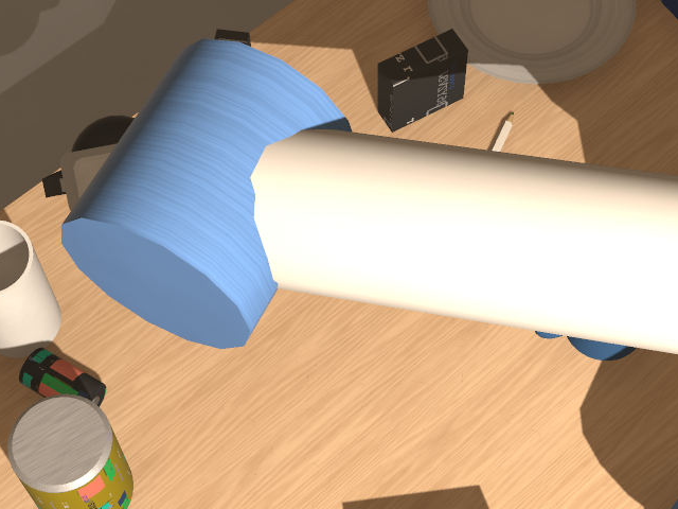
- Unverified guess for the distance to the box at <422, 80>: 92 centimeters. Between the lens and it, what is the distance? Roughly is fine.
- 121 centimeters.
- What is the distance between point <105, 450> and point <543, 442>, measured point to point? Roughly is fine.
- 34 centimeters.
